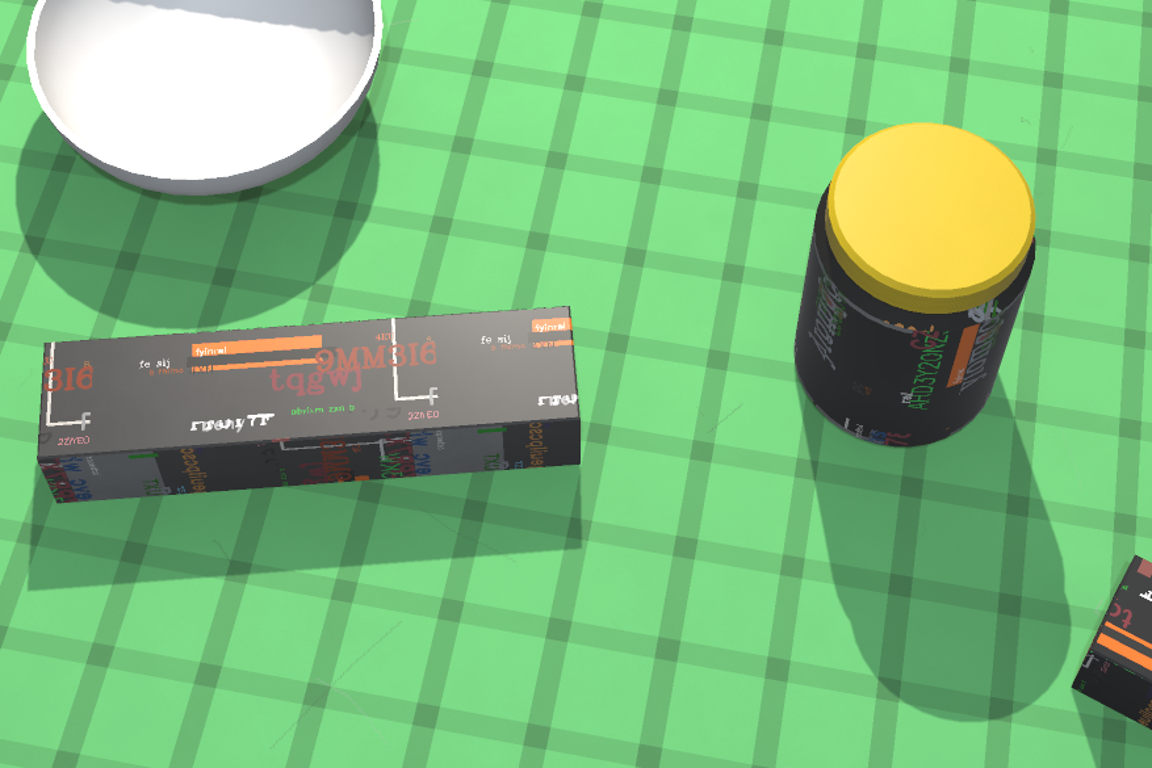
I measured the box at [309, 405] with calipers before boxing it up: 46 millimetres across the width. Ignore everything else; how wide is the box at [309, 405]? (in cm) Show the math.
Physical size = 4.6 cm, as given
No estimate is needed, so the answer is 4.6 cm.
